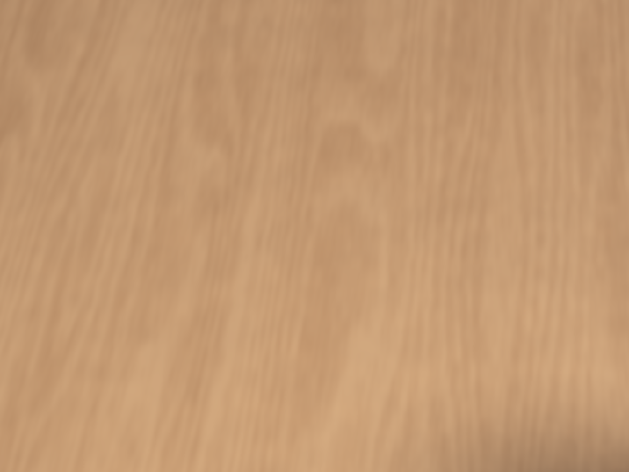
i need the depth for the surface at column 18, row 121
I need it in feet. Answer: The depth is 8.9 feet.
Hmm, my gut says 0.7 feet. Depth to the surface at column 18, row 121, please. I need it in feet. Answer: That's 8.9 feet.
